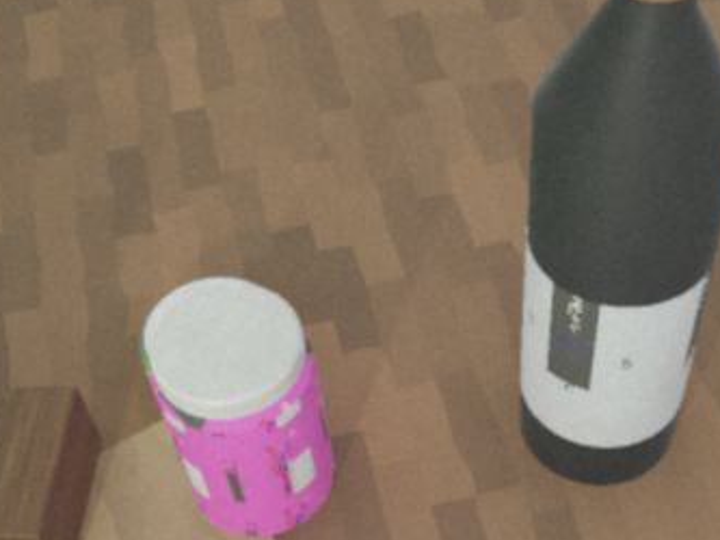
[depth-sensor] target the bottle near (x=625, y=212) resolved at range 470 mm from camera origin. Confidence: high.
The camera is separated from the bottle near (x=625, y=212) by 470 mm.
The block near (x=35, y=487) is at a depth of 596 mm.
